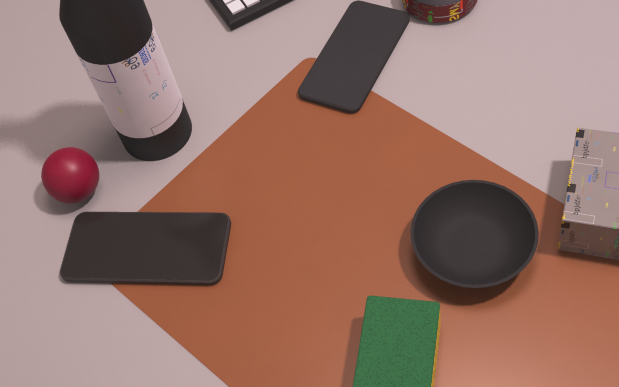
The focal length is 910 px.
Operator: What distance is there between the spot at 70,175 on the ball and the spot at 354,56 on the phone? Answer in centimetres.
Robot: 32.3 centimetres.
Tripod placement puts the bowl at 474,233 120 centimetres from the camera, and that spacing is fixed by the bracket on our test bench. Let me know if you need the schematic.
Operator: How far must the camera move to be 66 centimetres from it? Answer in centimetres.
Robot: 54 centimetres.
